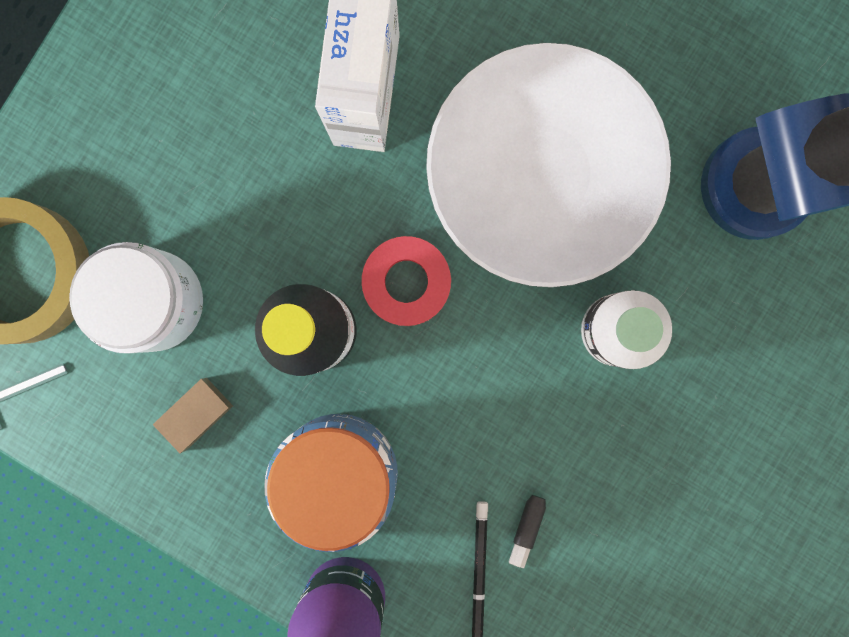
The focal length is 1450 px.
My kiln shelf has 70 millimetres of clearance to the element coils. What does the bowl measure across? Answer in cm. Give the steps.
Depth: about 103.4 cm
Endpoints: (440, 219), (656, 110)
Size in the image = sqrt((656 - 440)^2 + (219 - 110)^2) = 242 px
True size = depth * size in the image / focal length = 103.4 * 242 / 1450 = 17.3 cm
